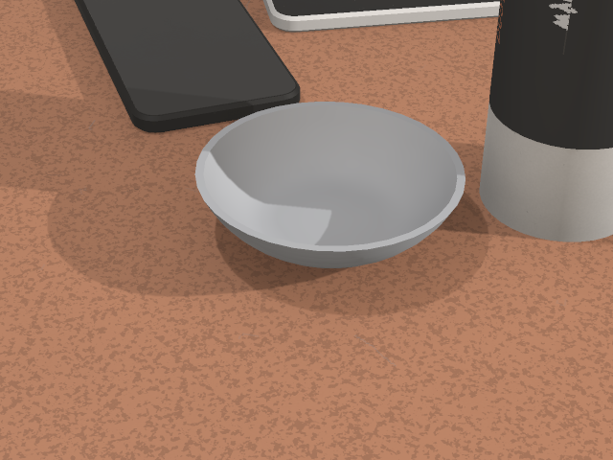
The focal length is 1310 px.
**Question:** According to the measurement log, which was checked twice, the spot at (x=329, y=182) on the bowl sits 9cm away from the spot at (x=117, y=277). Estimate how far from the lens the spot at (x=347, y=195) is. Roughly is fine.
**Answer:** 48cm

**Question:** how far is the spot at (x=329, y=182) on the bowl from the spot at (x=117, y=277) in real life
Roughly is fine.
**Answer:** 9cm

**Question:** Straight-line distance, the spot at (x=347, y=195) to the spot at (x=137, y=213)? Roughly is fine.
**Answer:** 8cm

